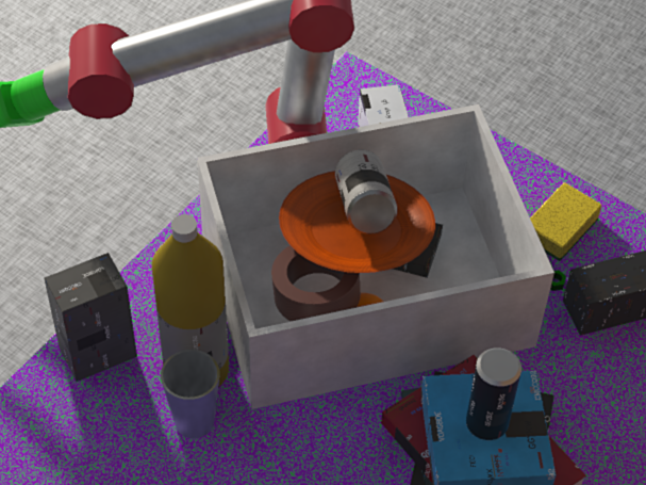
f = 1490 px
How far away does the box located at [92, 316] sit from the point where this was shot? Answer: Maybe 1.9 m.
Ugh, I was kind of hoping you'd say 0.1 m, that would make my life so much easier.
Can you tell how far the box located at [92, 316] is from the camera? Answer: The depth is 1.9 m.
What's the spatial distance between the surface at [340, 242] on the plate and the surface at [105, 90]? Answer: Looks like 0.37 m.
